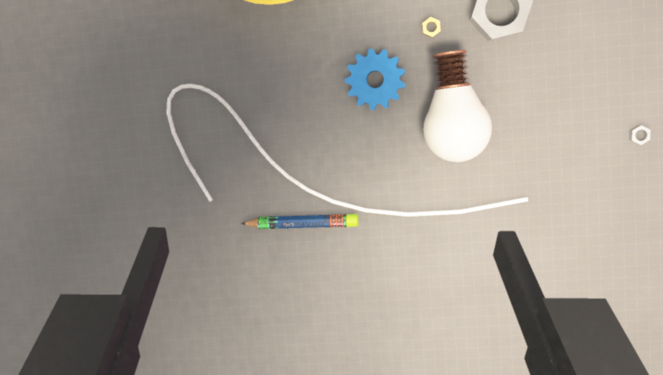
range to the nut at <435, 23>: 45 centimetres.
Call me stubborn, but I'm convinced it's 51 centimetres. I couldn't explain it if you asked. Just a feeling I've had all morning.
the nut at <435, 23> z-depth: 45 centimetres.
